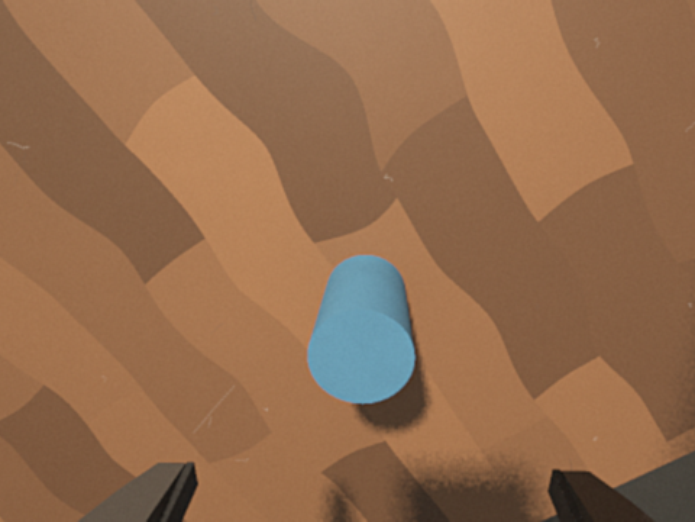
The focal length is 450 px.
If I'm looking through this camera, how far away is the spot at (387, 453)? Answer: about 24 centimeters
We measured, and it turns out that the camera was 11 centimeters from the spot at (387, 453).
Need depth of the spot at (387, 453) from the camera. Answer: 11 centimeters
